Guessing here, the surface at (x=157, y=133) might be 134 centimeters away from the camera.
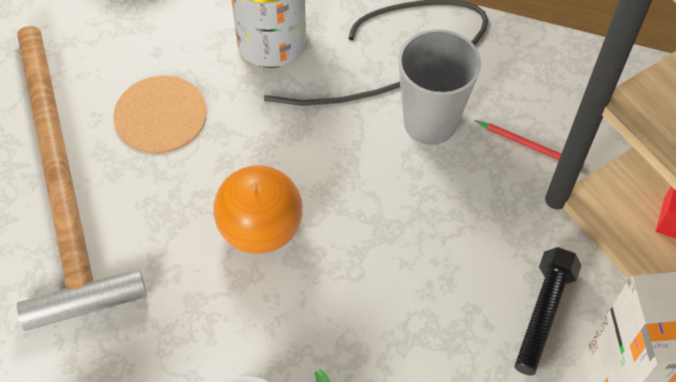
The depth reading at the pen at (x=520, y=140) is 97 centimeters.
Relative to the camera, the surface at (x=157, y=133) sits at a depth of 97 centimeters.
